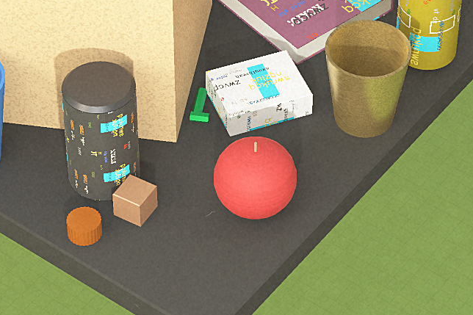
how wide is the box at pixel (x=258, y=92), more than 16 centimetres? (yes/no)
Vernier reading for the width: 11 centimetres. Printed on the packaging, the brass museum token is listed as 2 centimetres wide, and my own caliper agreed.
no

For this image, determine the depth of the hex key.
224 centimetres

